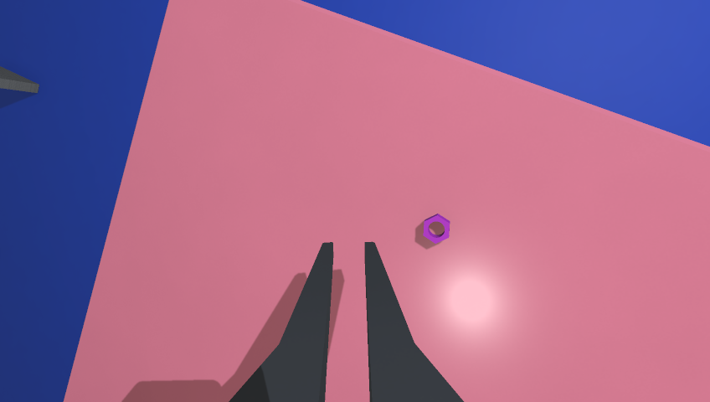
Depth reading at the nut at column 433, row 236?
Roughly 154 mm from the viewpoint.
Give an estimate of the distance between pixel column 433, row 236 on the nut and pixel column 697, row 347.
About 98 mm, straight-line.
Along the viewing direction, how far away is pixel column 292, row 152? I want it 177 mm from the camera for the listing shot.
The depth is 169 mm.
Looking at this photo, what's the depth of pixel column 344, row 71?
Close to 159 mm.
